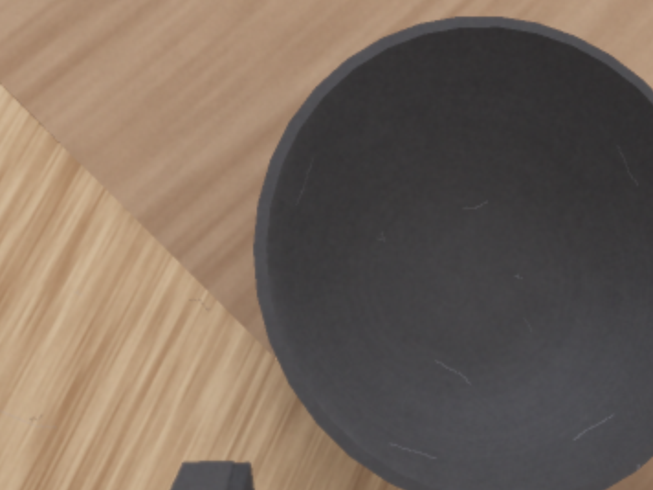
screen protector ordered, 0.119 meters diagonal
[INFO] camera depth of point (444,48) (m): 0.235
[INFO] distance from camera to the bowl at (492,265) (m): 0.258
